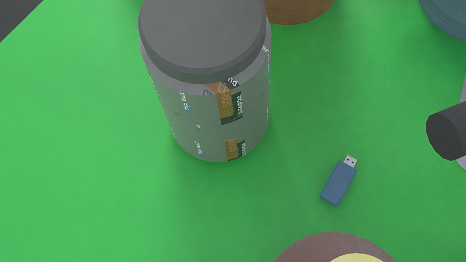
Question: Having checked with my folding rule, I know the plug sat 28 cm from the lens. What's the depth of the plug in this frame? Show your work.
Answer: Depth = 28.0 cm (as stated)
So the depth is 28.0 cm.
